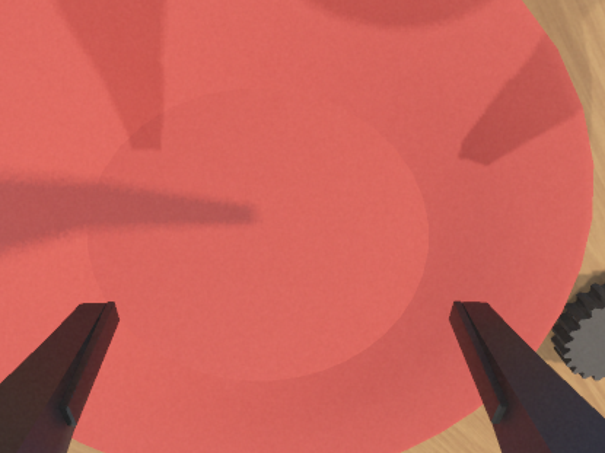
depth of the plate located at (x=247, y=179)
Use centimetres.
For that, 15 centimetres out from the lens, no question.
15
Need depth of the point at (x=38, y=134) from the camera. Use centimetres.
13.2
